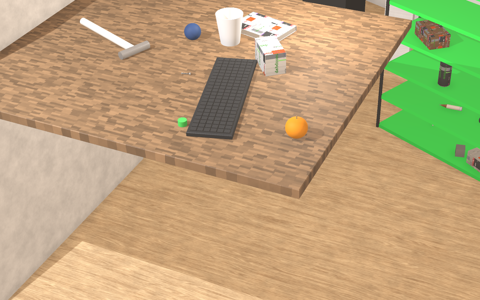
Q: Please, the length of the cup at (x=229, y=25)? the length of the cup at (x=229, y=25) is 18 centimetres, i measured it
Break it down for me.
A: True span ≈ 18.0 cm (from the question)
No estimate is needed, so the answer is 18.0 cm.
